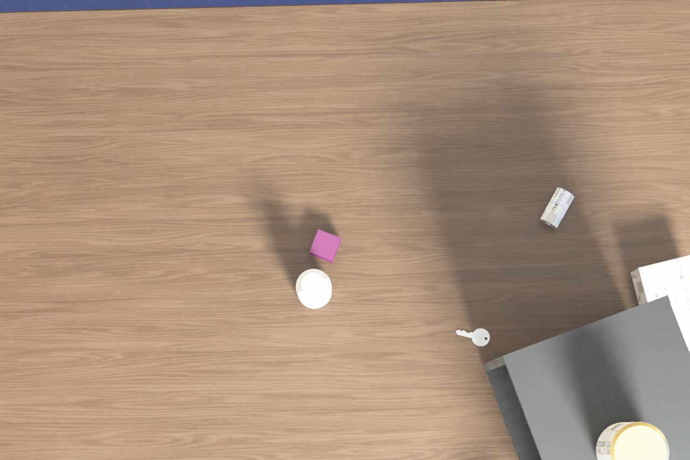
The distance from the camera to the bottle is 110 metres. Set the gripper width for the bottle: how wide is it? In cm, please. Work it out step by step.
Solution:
110 metres can't be right, so I'll go by the picture.
Depth ≈ 240.0 cm
Opposite edges: (296, 291), (330, 286)
Size in pixels = sqrt((330 - 296)^2 + (291 - 286)^2) = 34 px
Focal length ≈ 1840 px
Actual size = depth * size in pixels / focal length = 240.0 * 34 / 1840 = 4.4 cm
